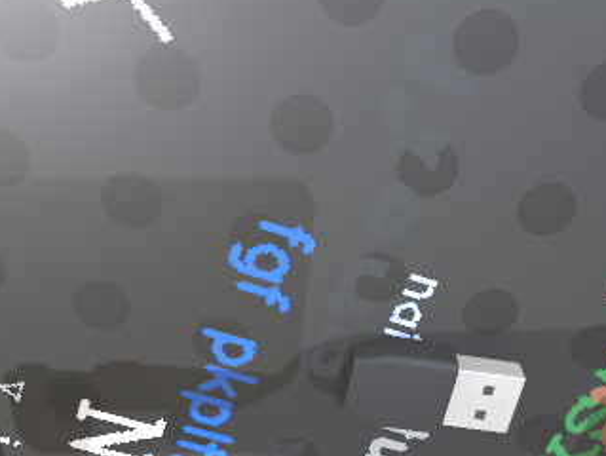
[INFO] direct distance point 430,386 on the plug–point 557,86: 5cm.
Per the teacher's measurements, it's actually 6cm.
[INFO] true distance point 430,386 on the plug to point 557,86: 6cm.
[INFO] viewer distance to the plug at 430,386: 14cm.
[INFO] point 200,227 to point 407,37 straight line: 5cm.
